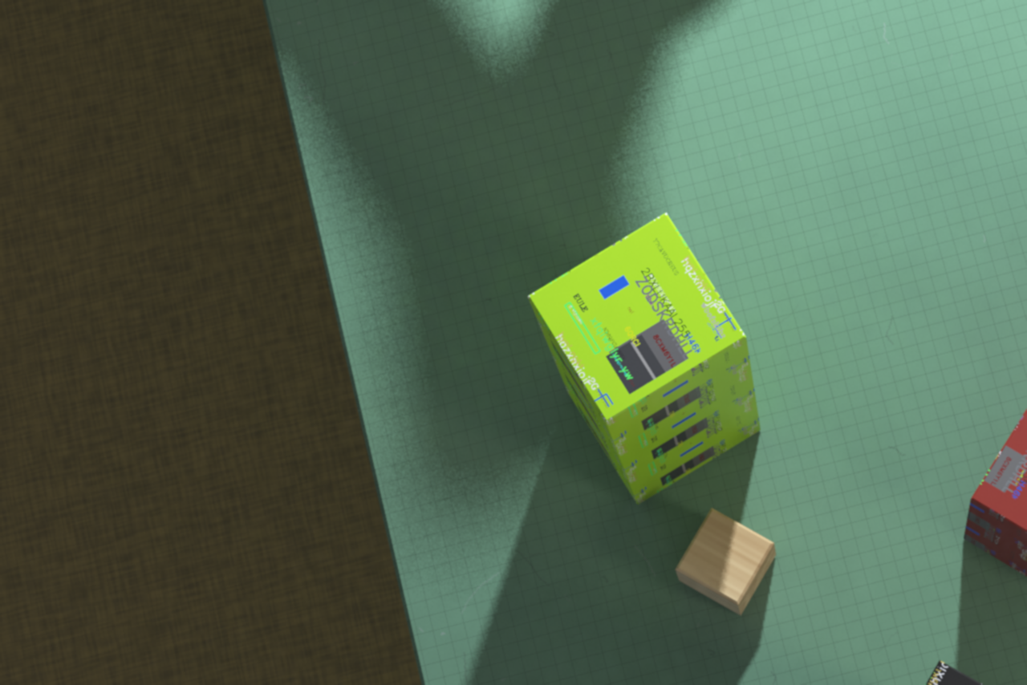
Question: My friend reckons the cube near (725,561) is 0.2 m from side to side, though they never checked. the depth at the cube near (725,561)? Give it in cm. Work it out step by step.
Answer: Actual span ≈ 3.9 cm
Edge pixels: (692, 541), (760, 581)
Span in pixels = √((760 - 692)² + (581 - 541)²) = 79 px
Focal length ≈ 3010 px
Distance = focal length · actual span / span in pixels = 3010 · 3.9 / 79 = 148.6 cm
